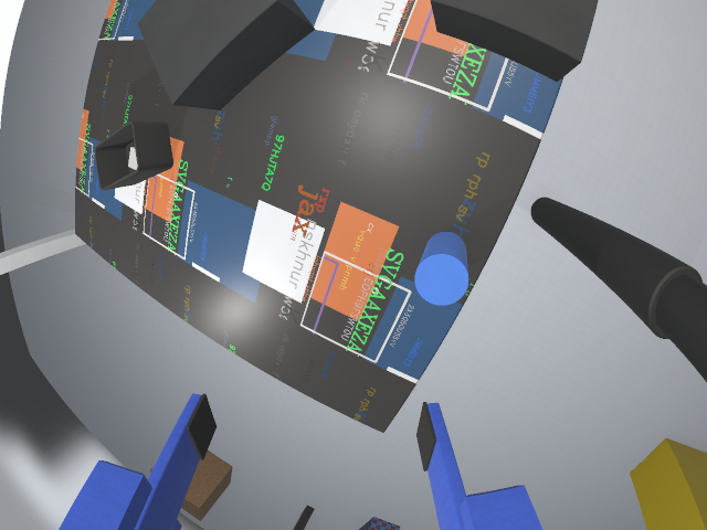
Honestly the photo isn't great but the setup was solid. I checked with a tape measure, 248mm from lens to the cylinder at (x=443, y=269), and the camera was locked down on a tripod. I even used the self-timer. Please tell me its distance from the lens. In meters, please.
0.248 metres
